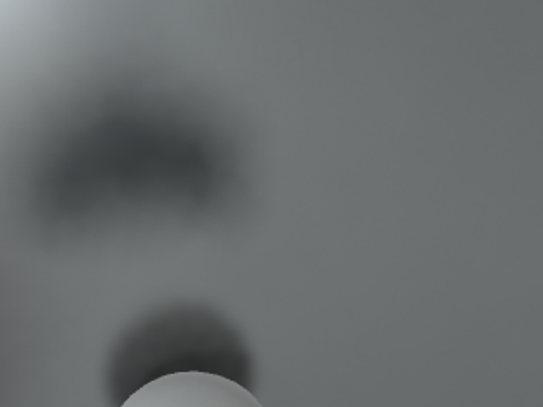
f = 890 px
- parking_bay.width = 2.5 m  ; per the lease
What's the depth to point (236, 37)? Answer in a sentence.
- Measured from the camera, point (236, 37) is 0.186 m away.
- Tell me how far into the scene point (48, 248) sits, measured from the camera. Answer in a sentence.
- The range from the camera to point (48, 248) is 0.193 m.
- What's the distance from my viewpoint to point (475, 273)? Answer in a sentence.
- Measured from the camera, point (475, 273) is 0.213 m away.
